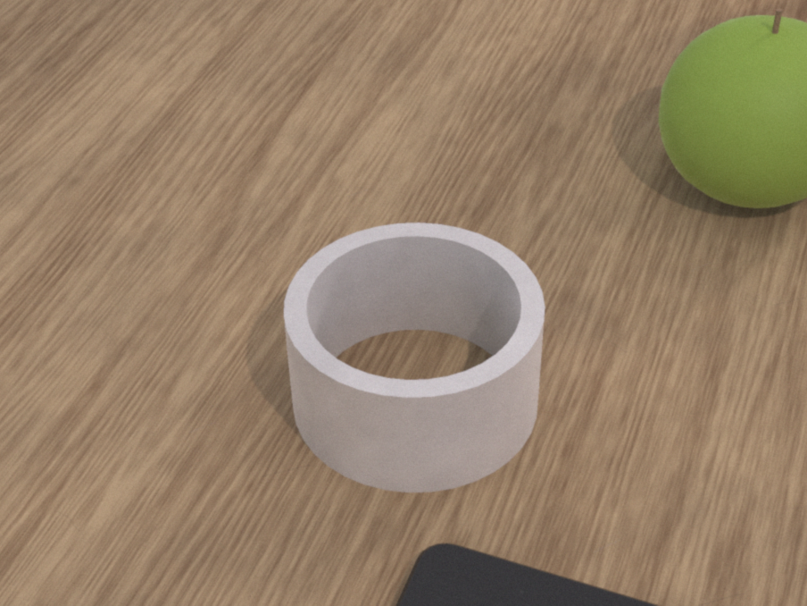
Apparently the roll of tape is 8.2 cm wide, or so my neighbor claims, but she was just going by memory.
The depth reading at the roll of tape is 44 cm.
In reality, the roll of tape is 8.7 cm wide.
